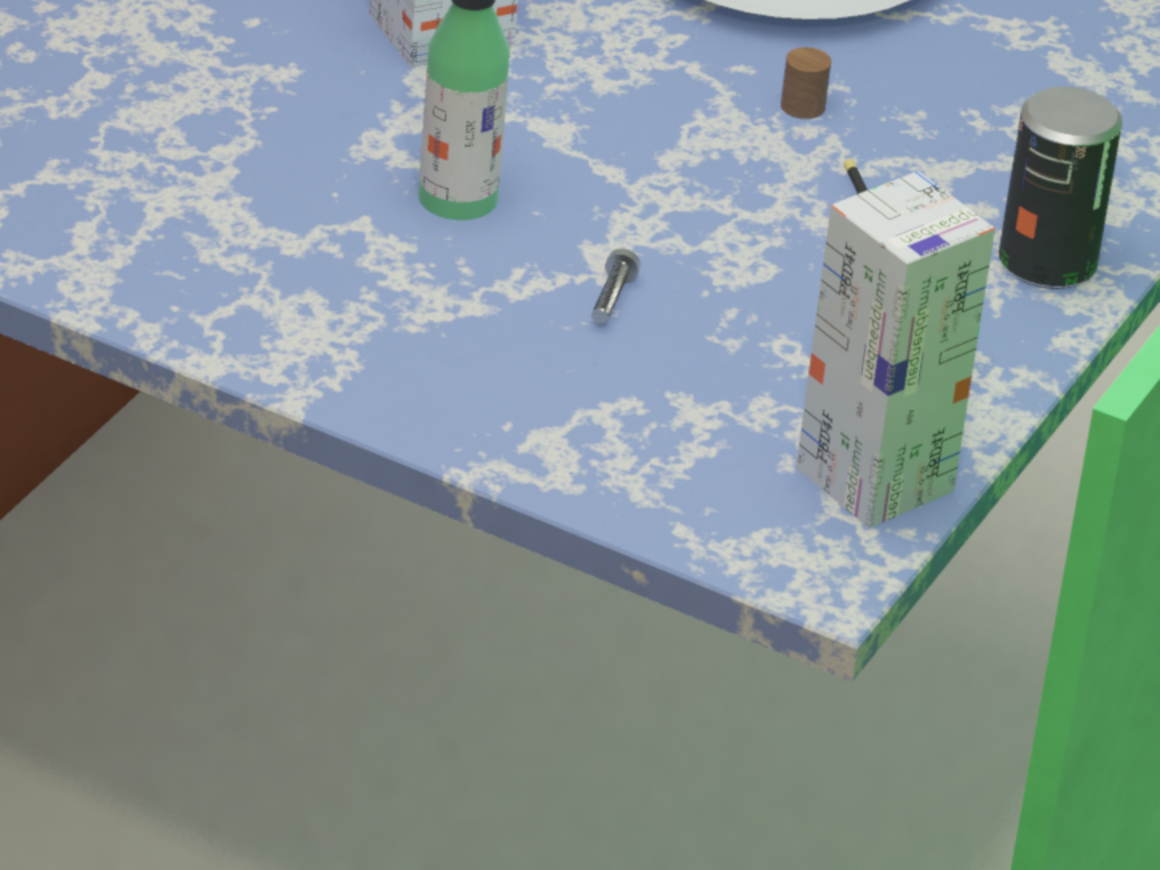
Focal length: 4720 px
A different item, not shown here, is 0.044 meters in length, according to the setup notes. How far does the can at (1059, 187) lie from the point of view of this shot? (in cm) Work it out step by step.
True size ≈ 13.4 cm
Edge pixels: (1041, 287), (1076, 88)
Size in pixels = √((1076 − 1041)² + (287 − 88)²) = 202 px
Distance from the camera = focal length × true size ÷ size in pixels = 4720 × 13.4 ÷ 202 = 313.1 cm
